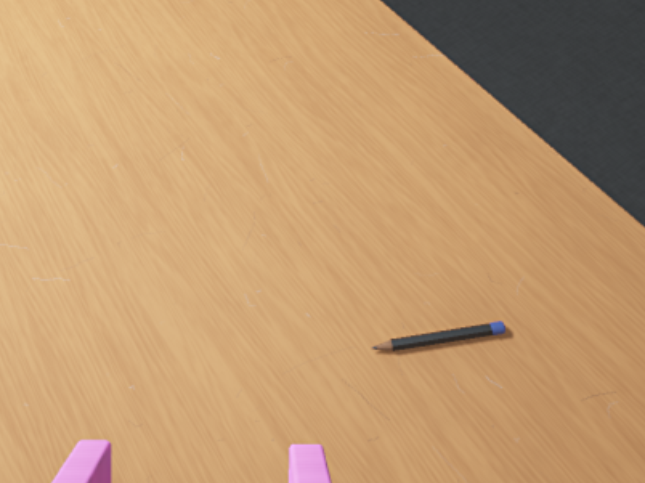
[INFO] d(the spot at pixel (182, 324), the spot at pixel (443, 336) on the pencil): 0.18 m
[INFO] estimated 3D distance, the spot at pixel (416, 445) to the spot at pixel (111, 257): 0.258 m
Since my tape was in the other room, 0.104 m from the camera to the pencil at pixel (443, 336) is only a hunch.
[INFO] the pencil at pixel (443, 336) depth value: 0.436 m
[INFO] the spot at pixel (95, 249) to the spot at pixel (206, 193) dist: 0.097 m
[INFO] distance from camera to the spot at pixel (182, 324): 0.457 m
